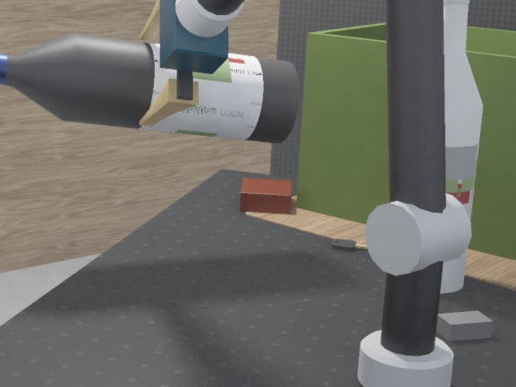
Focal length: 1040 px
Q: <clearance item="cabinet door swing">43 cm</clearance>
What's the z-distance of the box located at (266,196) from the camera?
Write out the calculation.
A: Physical span: about 6.1 cm
Opposite edges: (240, 194), (290, 197)
Apparent span = sqrt((290 - 240)^2 + (197 - 194)^2) = 50 px
Distance from the camera = focal length * physical span / apparent span = 1040 * 6.1 / 50 = 126.9 cm
